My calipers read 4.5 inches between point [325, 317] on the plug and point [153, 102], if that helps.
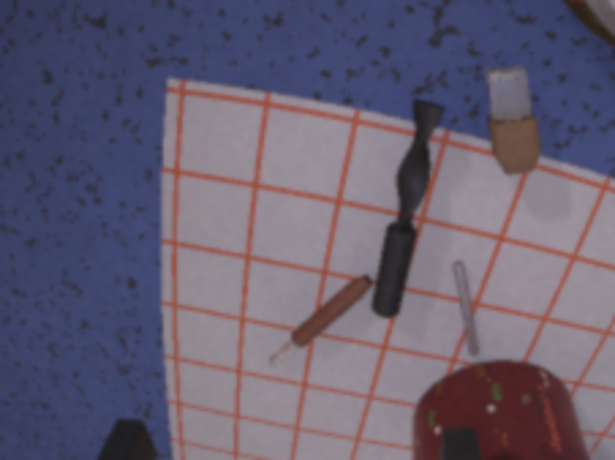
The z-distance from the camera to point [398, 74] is 7.4 inches.
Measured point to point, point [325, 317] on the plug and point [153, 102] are 4.5 inches apart.
